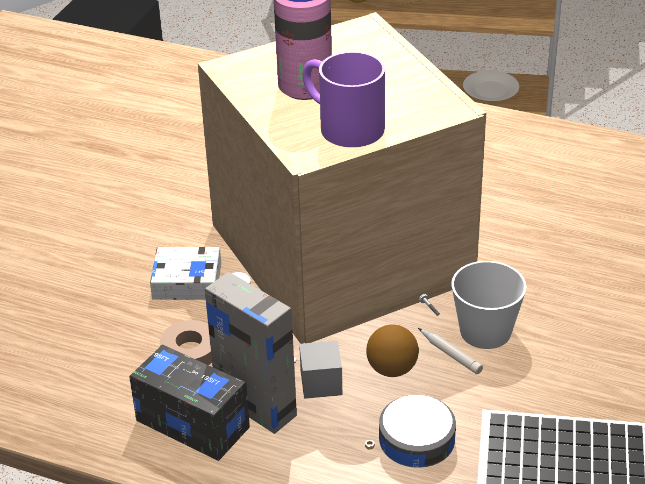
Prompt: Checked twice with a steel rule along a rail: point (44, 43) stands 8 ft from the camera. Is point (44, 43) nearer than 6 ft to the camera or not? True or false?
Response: False

